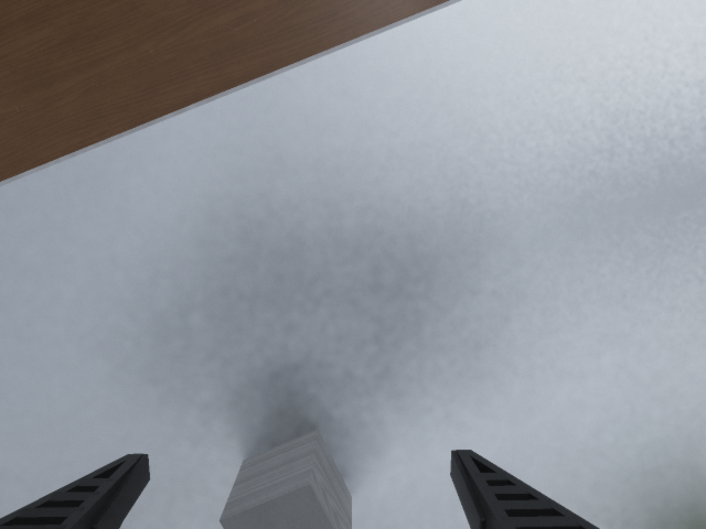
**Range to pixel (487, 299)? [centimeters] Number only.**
16.2

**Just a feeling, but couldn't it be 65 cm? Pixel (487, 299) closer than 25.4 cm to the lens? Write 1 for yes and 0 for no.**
1

